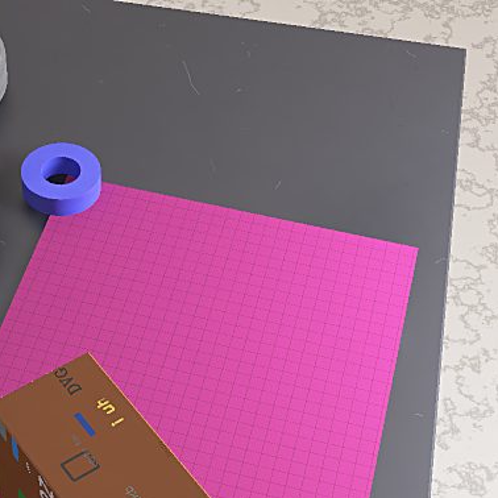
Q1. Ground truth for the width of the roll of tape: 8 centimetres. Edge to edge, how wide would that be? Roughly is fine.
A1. 8 centimetres.

